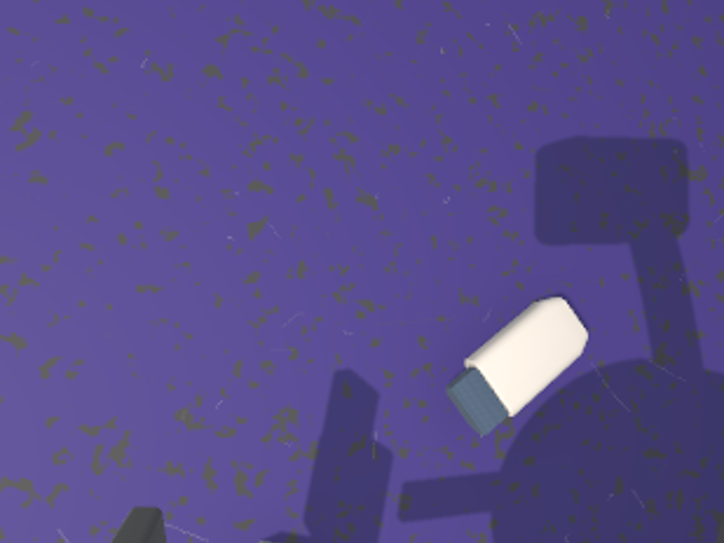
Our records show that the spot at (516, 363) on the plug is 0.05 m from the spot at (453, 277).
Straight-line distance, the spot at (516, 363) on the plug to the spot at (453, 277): 0.05 m.
